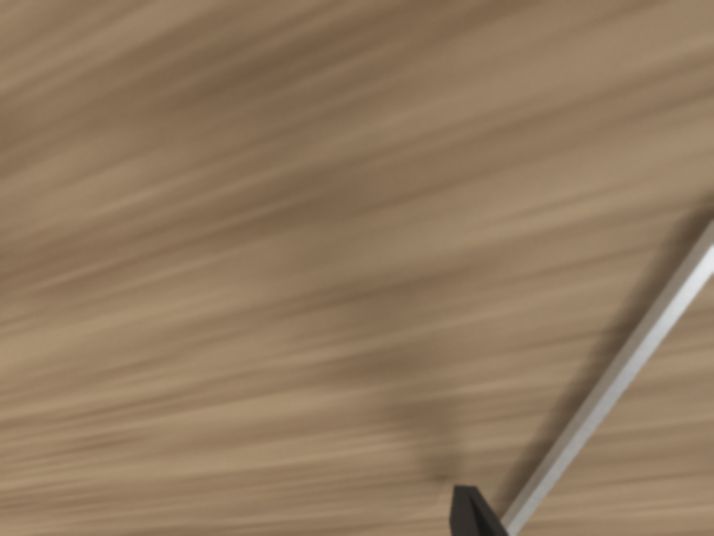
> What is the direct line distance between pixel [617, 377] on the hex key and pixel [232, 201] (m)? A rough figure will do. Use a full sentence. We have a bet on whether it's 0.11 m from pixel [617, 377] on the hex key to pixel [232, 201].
Between pixel [617, 377] on the hex key and pixel [232, 201], the distance is 0.06 m.
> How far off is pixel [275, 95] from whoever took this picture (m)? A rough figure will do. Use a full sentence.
Measured from the camera, pixel [275, 95] is 0.08 m away.
